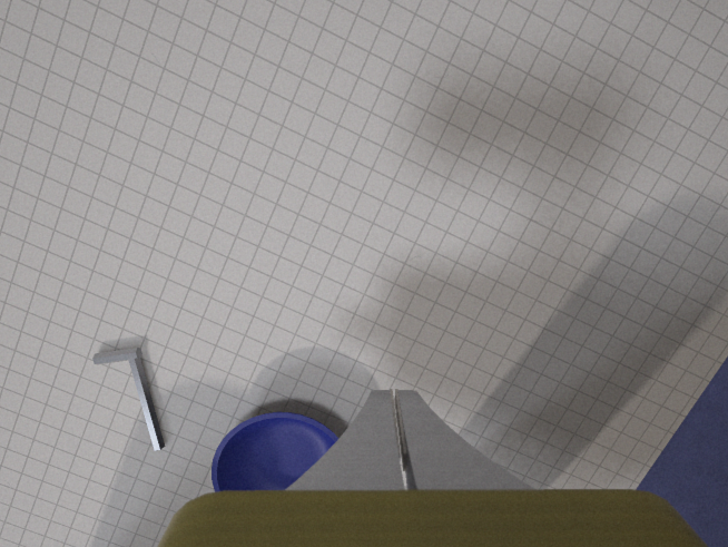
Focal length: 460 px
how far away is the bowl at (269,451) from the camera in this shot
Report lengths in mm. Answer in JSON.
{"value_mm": 273}
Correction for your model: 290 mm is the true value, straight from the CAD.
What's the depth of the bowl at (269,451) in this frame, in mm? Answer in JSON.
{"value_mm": 290}
